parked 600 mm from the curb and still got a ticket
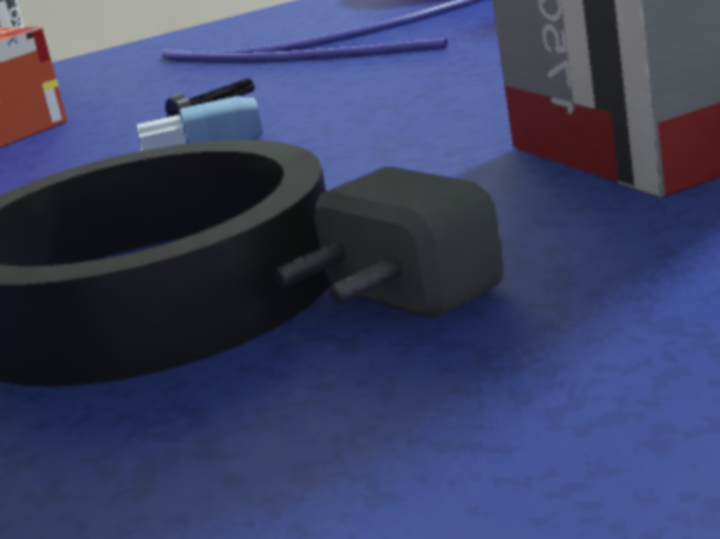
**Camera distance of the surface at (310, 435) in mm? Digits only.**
230

